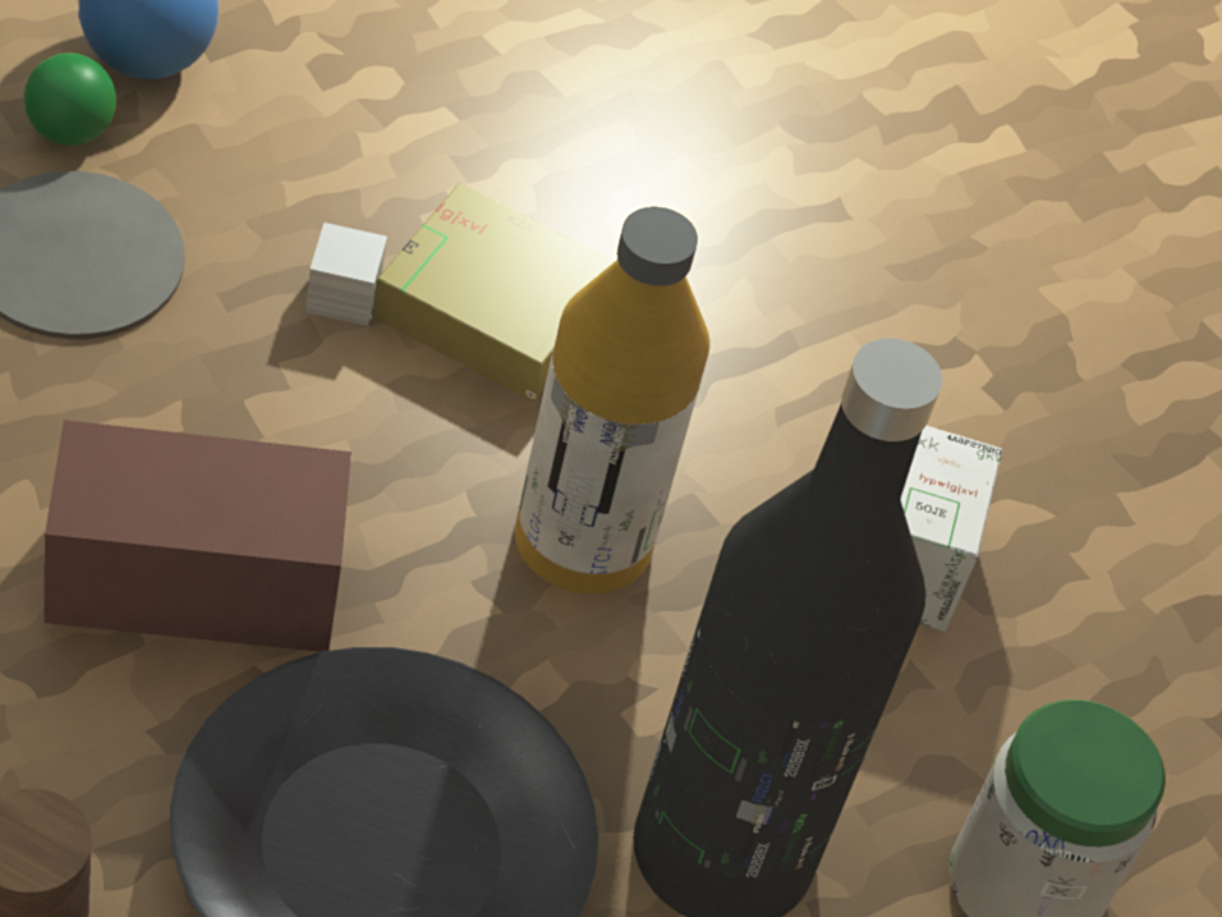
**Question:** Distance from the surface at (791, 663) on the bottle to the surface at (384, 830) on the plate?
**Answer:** about 22.2 centimeters

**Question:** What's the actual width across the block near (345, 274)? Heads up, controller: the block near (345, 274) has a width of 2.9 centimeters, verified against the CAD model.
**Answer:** 2.9 centimeters

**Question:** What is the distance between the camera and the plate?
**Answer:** about 116.5 centimeters

